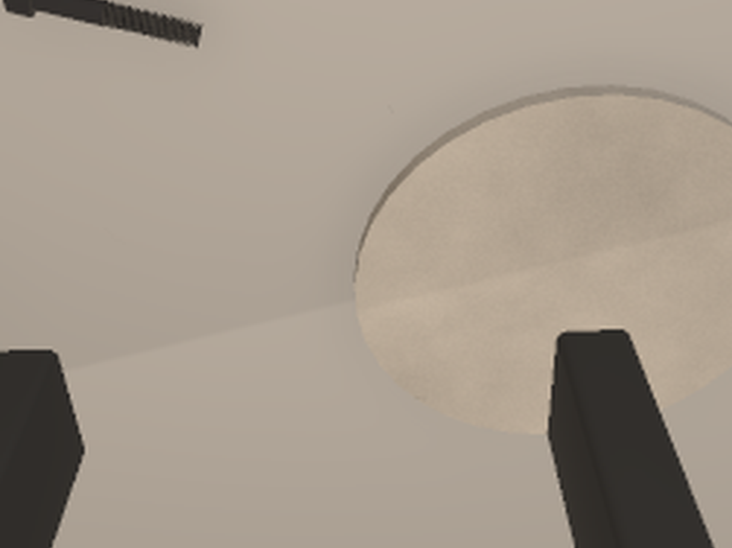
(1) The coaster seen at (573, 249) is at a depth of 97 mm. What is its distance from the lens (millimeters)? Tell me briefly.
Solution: From what you told me, 97 mm.
